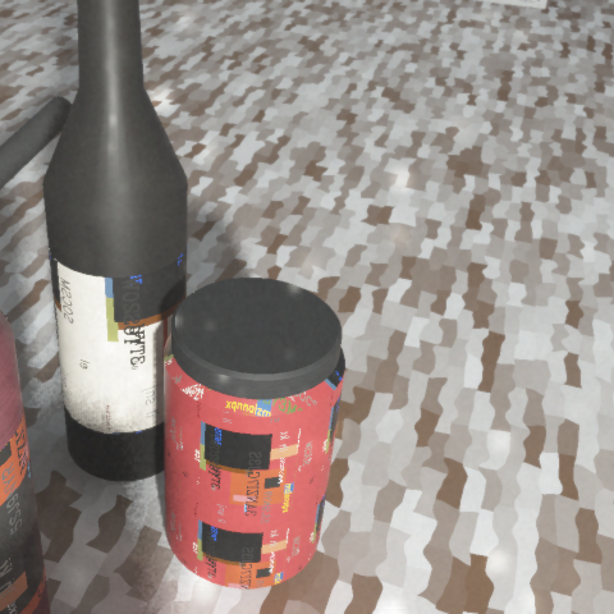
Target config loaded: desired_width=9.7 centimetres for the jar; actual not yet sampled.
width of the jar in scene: 8.5 centimetres
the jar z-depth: 39.1 centimetres
